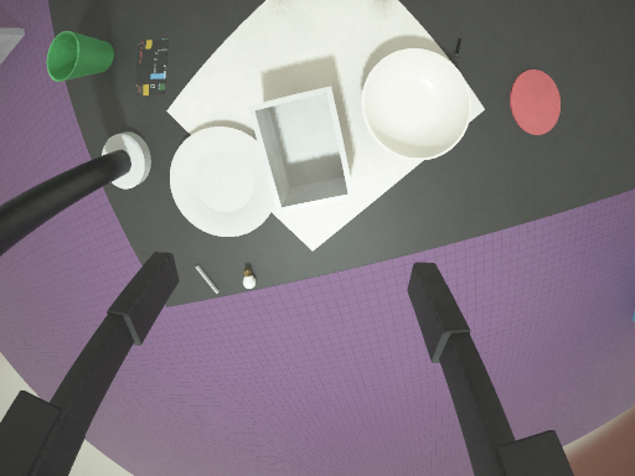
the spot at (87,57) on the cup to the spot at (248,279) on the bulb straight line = 42.3 centimetres
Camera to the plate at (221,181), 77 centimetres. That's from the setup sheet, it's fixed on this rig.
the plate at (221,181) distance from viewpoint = 77 centimetres
